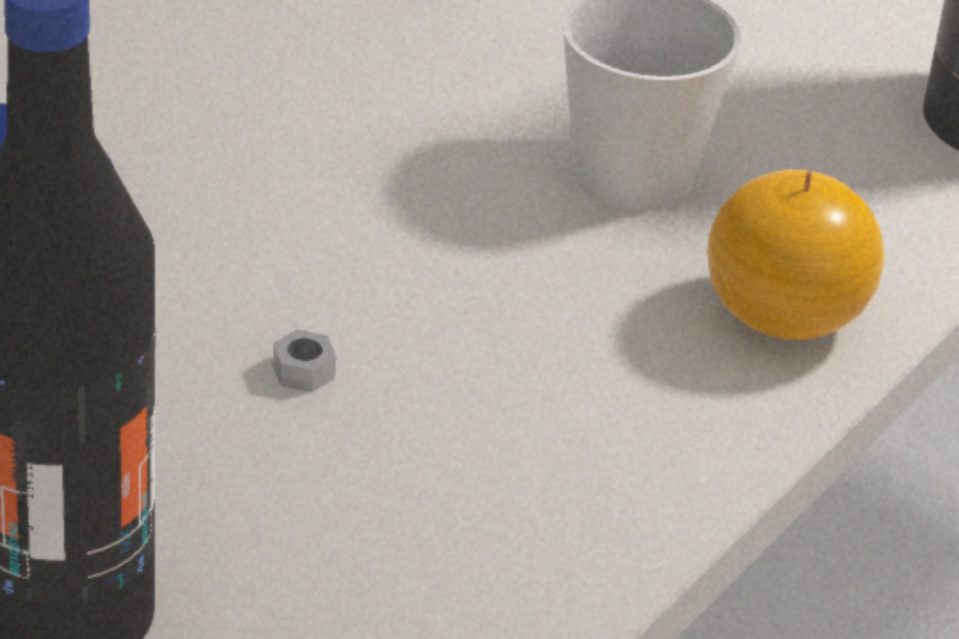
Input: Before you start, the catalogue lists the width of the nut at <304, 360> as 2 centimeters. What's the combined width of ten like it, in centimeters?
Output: 20 centimeters
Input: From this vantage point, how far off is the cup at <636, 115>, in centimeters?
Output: ~95.7 centimeters
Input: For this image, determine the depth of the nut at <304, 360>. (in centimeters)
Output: ~91.9 centimeters
